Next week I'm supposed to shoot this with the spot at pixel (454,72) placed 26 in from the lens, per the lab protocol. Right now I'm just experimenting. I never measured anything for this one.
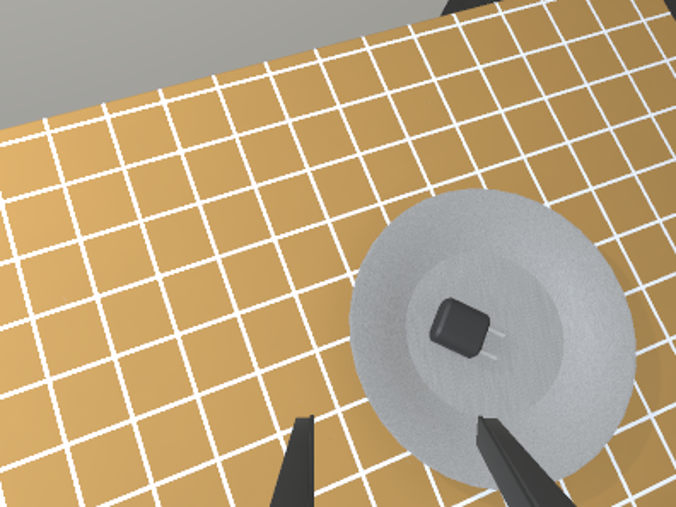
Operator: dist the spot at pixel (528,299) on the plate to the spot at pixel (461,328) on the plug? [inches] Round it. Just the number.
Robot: 3
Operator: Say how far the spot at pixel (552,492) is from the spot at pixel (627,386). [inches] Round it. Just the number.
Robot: 16
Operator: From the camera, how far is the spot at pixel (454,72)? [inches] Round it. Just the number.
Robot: 21
